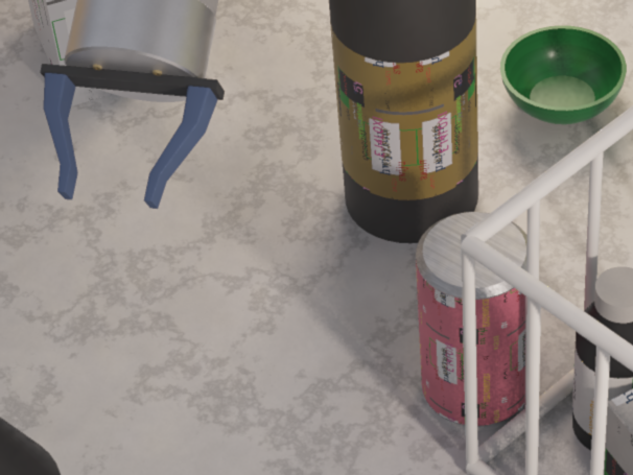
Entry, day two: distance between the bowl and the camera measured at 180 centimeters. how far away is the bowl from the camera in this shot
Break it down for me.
Depth = 180.0 cm, as given
There's nothing to calculate: the depth is 180.0 cm.
